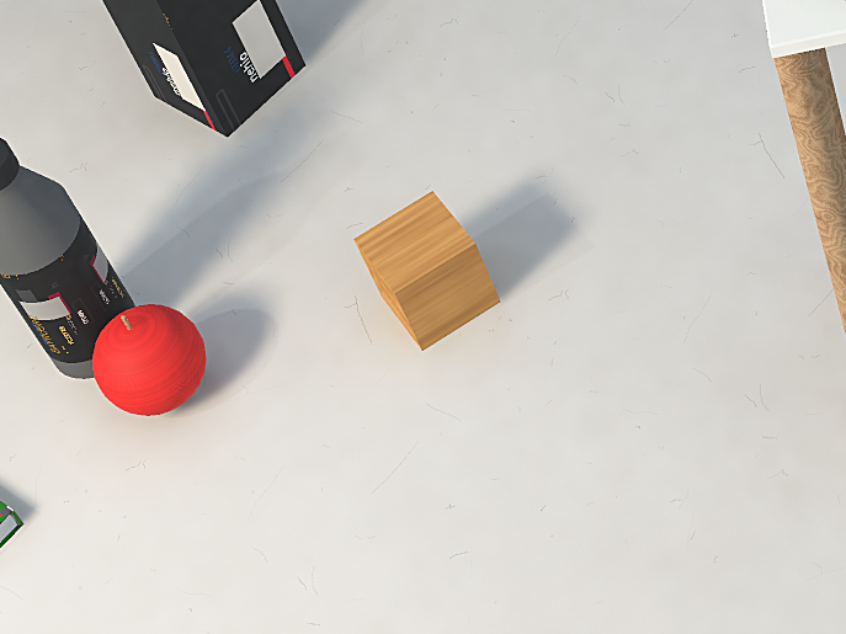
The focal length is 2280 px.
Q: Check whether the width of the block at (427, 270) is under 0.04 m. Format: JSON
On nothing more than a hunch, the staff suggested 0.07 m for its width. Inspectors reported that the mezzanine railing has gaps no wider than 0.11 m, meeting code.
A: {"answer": false}
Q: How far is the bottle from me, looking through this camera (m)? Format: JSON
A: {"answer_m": 1.21}
